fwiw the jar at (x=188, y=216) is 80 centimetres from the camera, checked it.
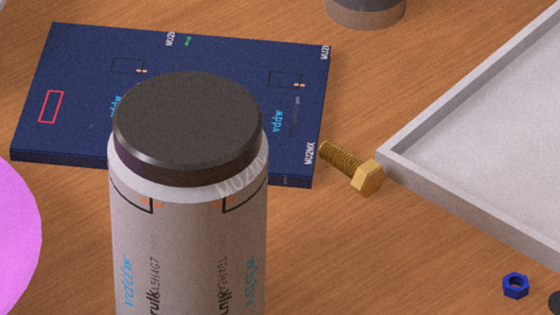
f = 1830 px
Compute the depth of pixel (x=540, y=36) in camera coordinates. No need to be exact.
Roughly 106 centimetres
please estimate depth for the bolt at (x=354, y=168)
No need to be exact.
Roughly 96 centimetres
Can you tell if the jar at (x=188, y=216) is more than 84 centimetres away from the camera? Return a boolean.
False
